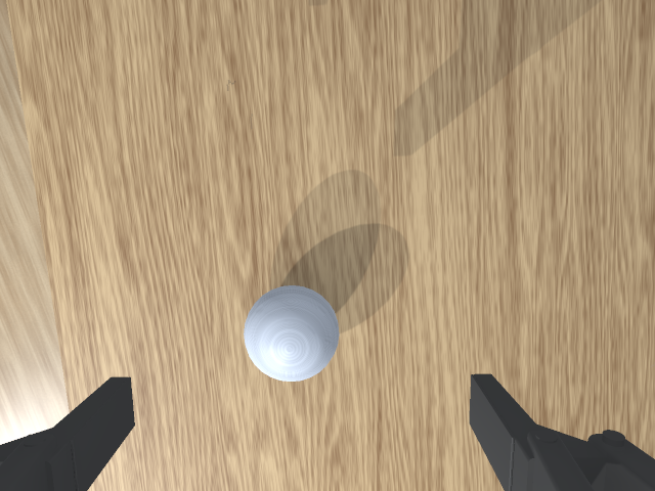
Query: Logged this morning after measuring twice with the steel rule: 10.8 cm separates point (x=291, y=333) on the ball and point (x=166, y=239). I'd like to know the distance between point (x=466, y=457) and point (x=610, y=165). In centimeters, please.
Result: 21.7 cm.
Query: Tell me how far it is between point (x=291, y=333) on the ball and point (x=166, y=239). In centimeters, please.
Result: 10.8 cm.
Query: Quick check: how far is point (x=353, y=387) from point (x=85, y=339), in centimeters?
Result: 17.9 cm.
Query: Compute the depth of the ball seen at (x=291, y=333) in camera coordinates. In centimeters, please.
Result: 26.3 cm.
